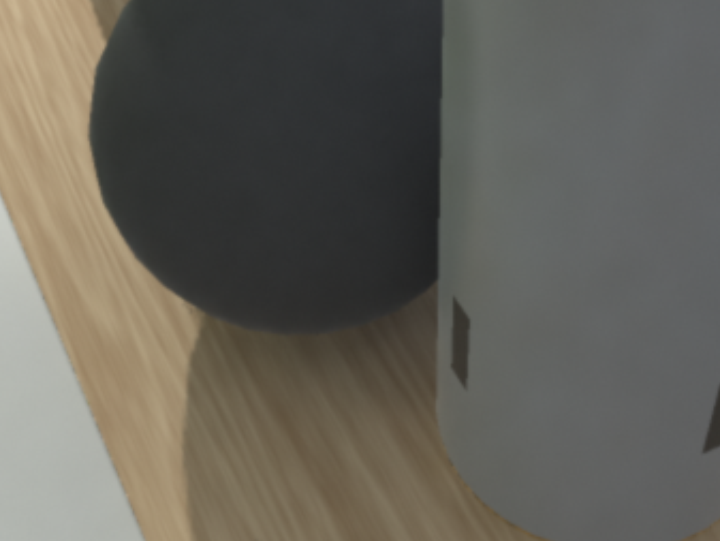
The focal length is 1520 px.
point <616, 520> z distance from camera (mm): 221
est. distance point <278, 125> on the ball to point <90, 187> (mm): 82
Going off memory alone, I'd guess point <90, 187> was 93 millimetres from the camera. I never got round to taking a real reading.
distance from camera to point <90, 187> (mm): 286
